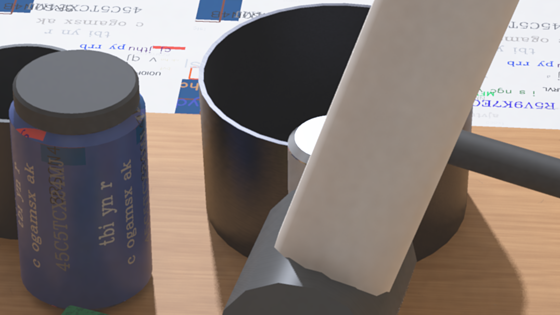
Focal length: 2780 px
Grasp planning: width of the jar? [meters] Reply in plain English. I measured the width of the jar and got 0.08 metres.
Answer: 0.08 metres wide.
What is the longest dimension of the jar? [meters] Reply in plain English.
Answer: 0.16 metres.
